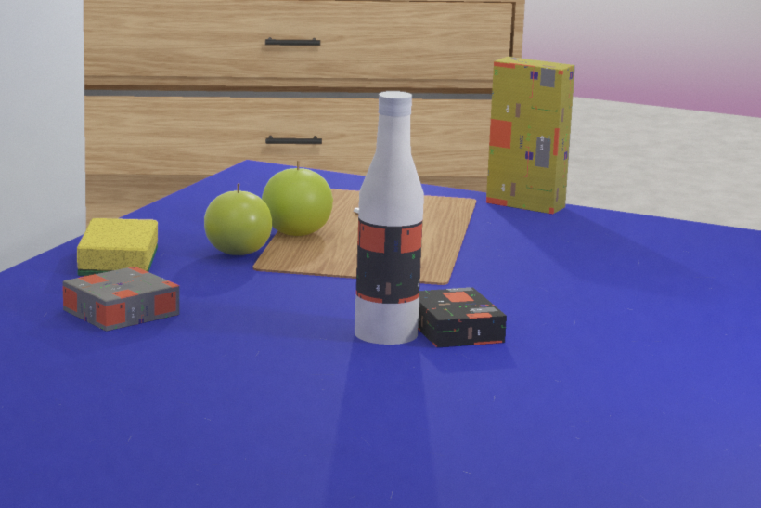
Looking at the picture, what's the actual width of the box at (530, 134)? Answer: 0.3 ft or so.
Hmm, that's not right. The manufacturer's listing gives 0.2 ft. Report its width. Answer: 0.2 ft
